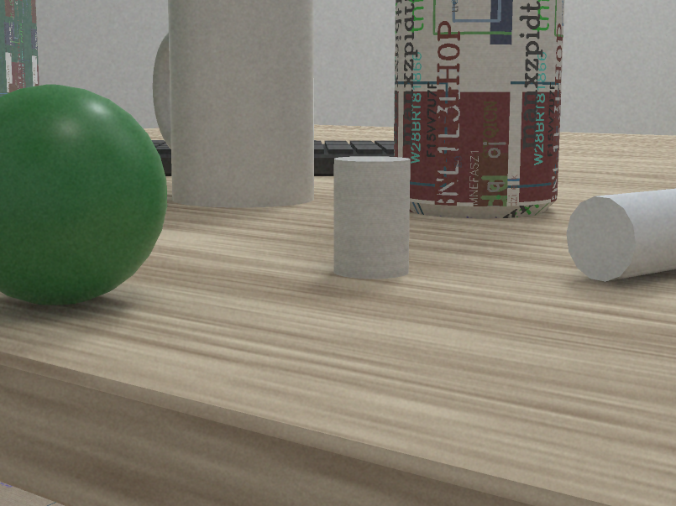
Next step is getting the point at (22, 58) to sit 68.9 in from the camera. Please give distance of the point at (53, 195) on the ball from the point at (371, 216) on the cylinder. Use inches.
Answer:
3.9
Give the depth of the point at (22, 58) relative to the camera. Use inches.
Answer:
22.9
